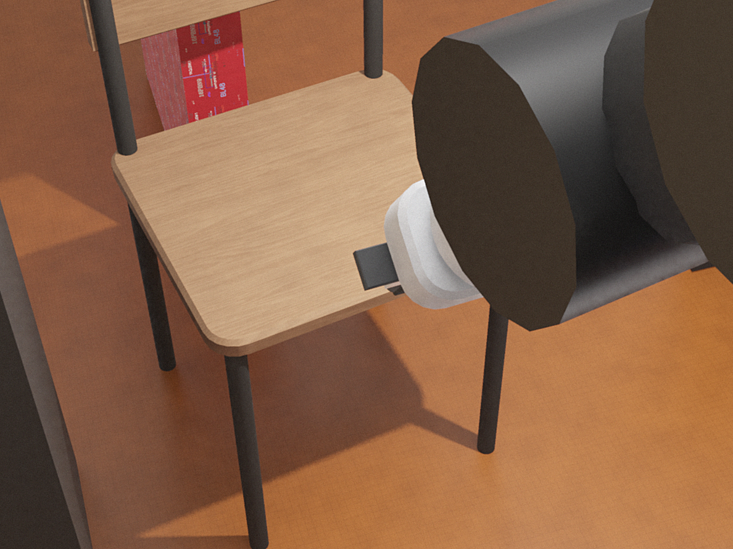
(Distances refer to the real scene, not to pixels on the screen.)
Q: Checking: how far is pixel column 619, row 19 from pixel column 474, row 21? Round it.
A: About 2.43 m, straight-line.
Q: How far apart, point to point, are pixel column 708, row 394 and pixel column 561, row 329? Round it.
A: My estimate is 0.26 m.
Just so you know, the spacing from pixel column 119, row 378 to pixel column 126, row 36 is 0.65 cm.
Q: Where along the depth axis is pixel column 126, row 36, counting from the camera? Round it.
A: Estimated at 1.62 m.
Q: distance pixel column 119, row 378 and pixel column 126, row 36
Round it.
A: 0.65 cm can't be right. It looks like about 0.65 m.
